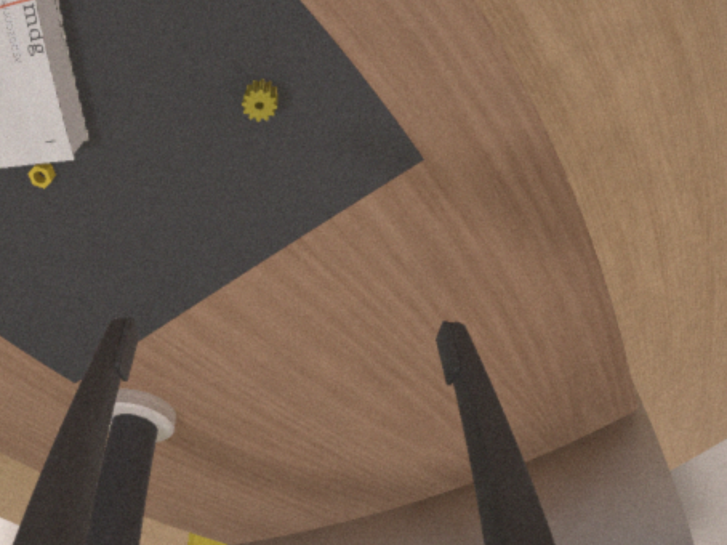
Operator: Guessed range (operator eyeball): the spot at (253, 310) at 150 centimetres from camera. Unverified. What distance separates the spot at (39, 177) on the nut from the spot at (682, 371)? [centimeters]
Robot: 257.9 centimetres
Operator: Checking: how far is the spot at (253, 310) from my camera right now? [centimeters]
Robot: 37.7 centimetres
